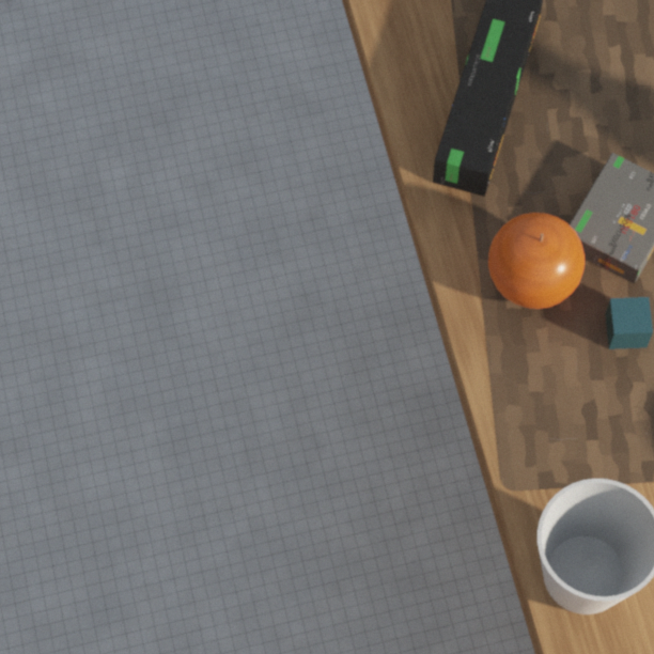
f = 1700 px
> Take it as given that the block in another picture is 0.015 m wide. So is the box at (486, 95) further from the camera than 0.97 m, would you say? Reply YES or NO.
YES.
